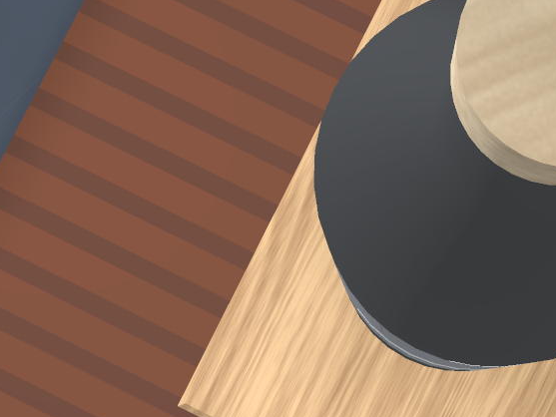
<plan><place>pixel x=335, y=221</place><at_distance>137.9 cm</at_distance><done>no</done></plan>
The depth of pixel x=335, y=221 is 30 cm.
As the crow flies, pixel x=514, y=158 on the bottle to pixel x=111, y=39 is 102.3 cm.
